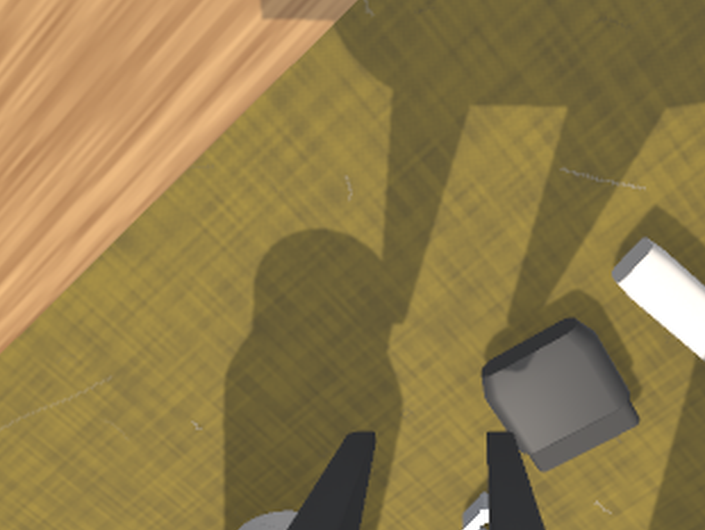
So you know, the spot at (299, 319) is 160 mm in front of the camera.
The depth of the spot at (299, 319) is 160 mm.
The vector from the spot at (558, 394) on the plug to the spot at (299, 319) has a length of 61 mm.
